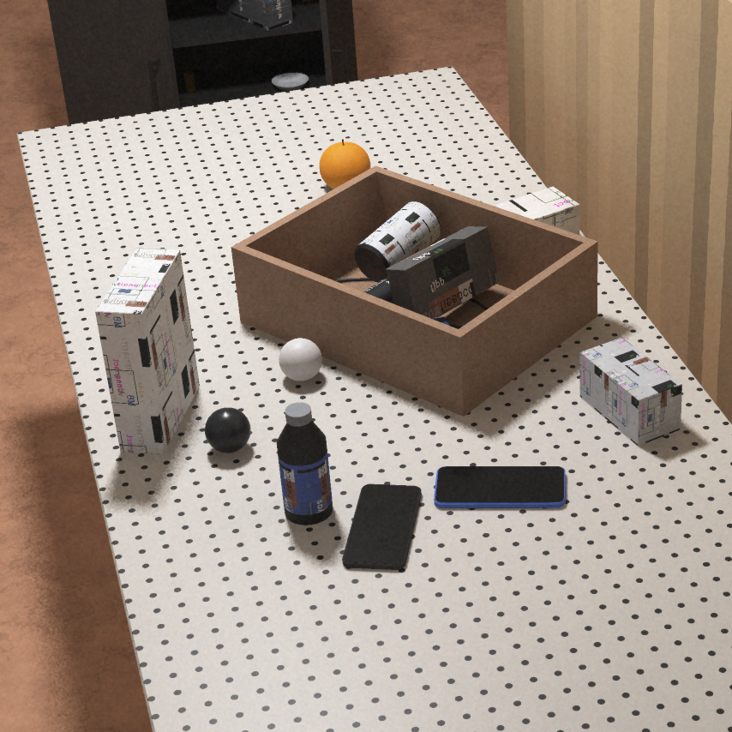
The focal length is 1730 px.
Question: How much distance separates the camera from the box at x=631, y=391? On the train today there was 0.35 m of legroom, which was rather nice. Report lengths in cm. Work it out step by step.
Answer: Real size ≈ 9.4 cm
Edges: (606, 419), (654, 363)
Size in pixels = √((654 - 606)² + (419 - 363)²) = 74 px
Distance = focal length · real size / size in pixels = 1730 · 9.4 / 74 = 219.8 cm
